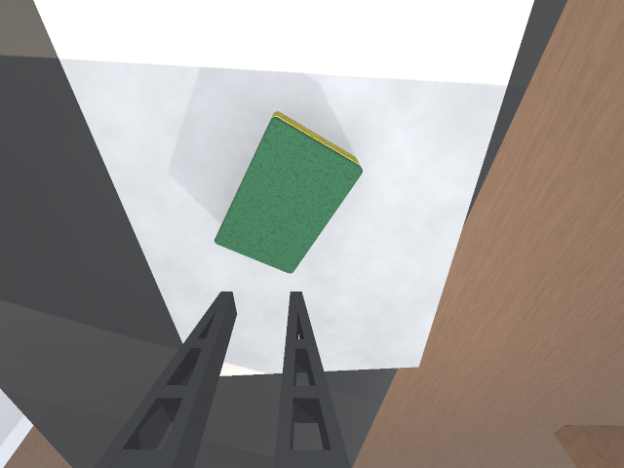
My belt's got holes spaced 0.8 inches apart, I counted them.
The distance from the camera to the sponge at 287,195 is 7.7 inches.
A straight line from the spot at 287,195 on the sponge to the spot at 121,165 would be 5 inches long.
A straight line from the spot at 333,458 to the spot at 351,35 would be 8 inches long.
